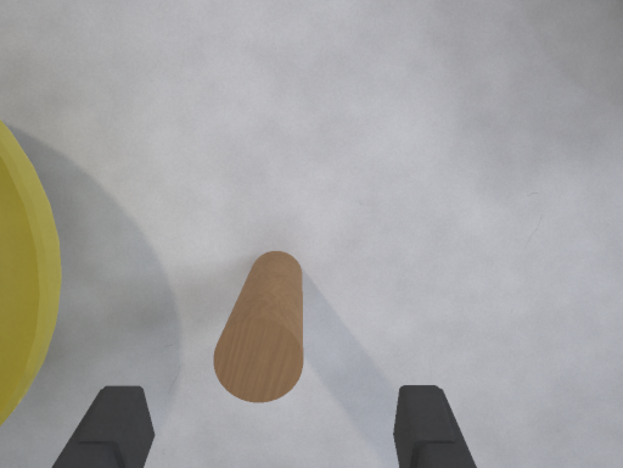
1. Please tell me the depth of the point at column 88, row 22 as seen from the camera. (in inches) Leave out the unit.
7.4
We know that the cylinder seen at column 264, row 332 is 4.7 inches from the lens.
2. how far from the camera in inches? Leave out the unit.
4.7
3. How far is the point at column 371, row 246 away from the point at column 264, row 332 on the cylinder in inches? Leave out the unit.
3.9
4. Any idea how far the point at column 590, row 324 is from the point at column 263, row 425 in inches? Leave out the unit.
6.7
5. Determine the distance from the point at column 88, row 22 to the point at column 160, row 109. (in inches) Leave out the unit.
1.8
